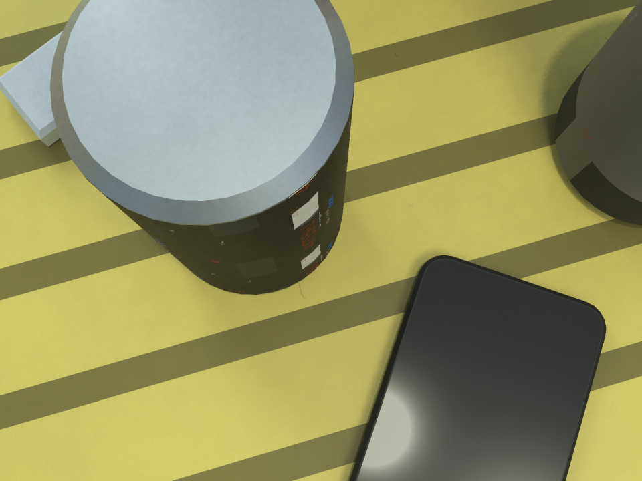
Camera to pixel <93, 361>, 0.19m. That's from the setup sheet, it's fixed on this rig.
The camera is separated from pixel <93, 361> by 0.19m.
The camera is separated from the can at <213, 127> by 0.11m.
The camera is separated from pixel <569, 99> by 0.19m.
